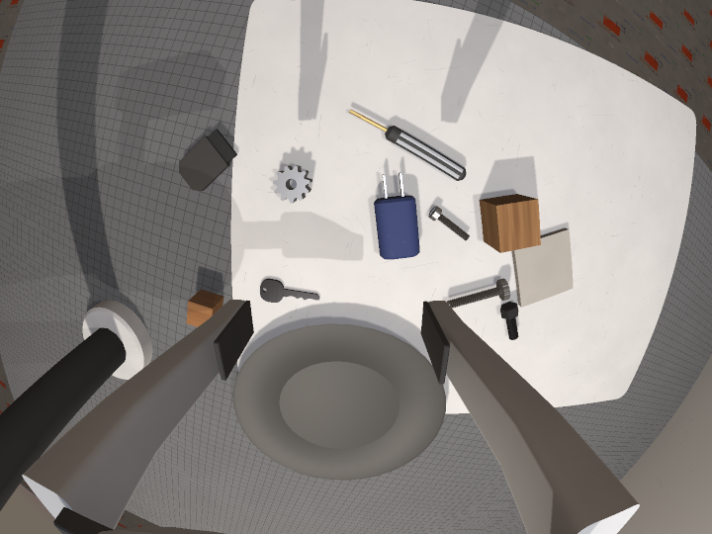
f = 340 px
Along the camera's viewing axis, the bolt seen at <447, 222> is 259 millimeters out.
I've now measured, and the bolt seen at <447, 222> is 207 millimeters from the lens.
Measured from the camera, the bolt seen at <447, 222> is 207 millimeters away.
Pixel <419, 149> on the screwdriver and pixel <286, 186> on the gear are 83 millimeters apart.
